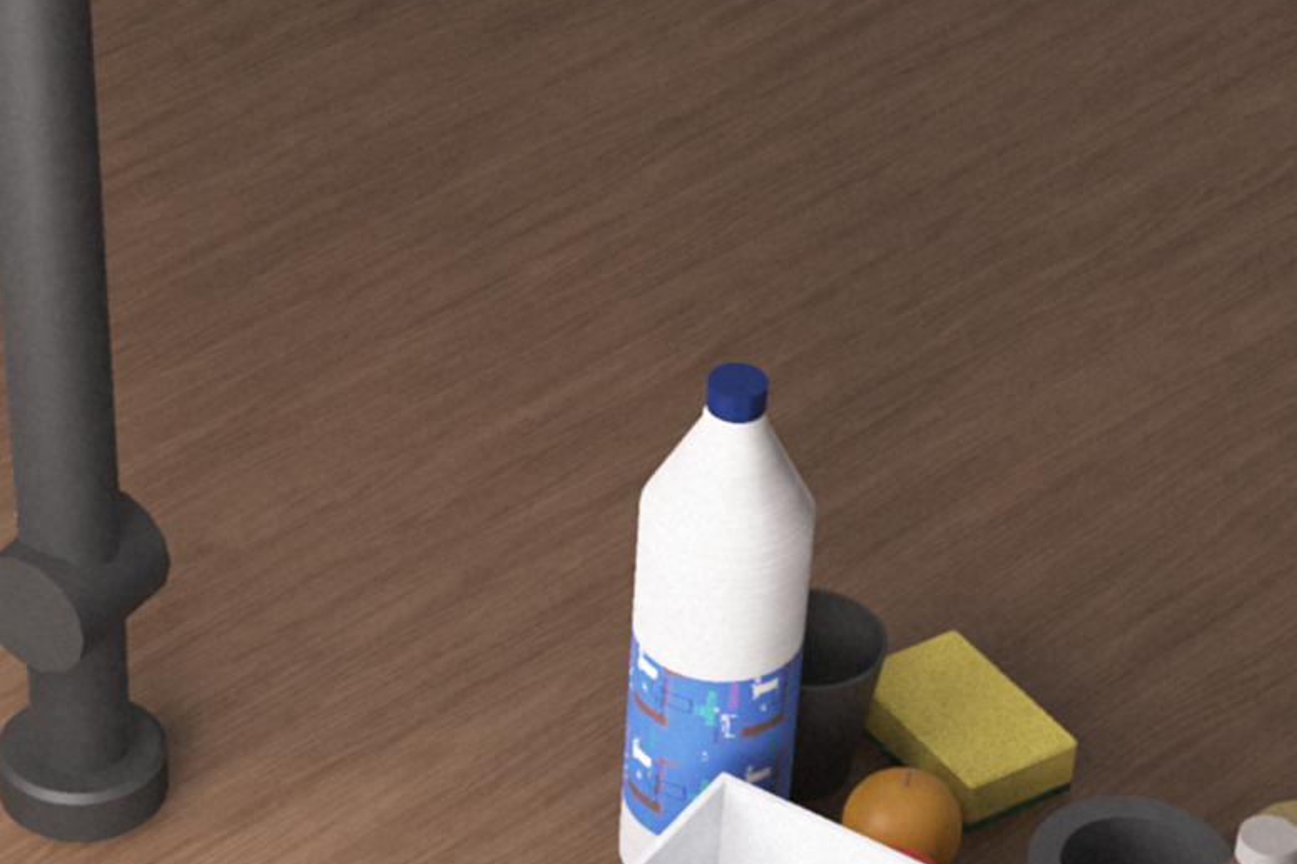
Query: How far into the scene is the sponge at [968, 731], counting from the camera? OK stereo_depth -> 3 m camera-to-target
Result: 3 m
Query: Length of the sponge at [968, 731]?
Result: about 0.16 m
